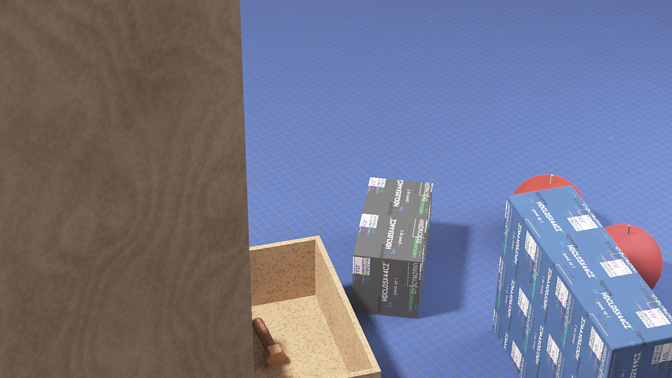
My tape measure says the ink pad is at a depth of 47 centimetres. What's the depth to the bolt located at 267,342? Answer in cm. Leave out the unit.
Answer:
118.2
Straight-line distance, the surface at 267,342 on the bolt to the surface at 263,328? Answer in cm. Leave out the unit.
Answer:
1.9
